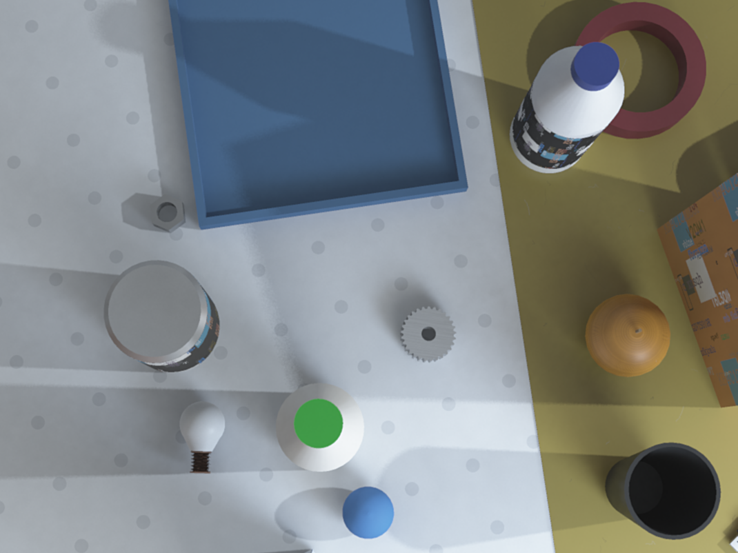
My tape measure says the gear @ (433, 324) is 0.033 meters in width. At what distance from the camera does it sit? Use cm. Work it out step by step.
Physical size ≈ 3.3 cm (from the question)
Opposite edges: (400, 334), (454, 334)
Size in pixels = 454 - 400 = 54 px
Focal length ≈ 1250 px
Distance from the camera = focal length × physical size / size in pixels = 1250 × 3.3 / 54 = 76.4 cm
